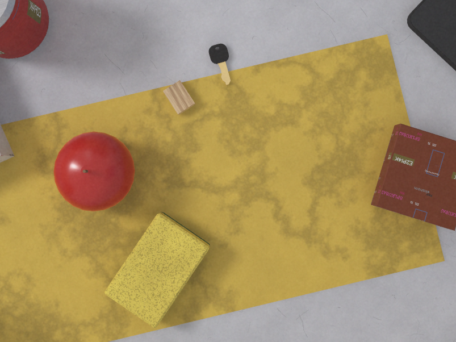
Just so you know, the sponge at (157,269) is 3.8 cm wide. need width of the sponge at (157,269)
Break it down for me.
True span ≈ 3.8 cm (as stated)
Answer: 3.8 cm
